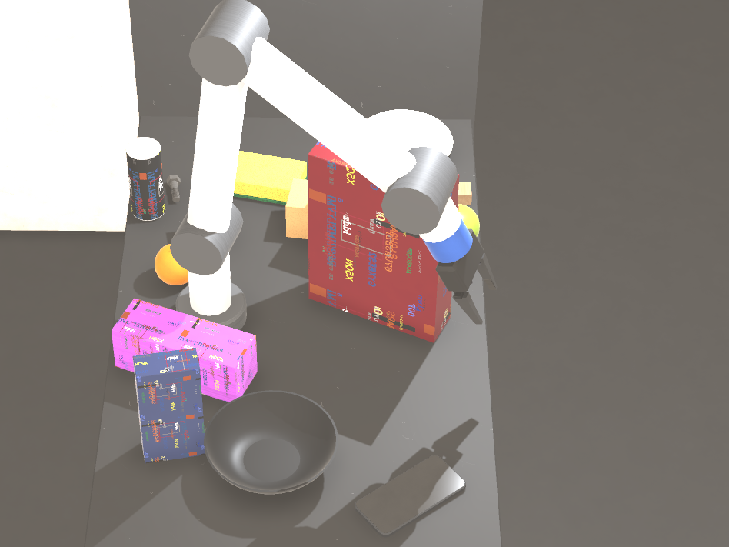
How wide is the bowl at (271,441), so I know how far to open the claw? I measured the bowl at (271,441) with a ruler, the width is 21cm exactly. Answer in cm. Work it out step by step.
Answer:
Real span = 21.0 cm (your figure)
Answer: 21.0 cm
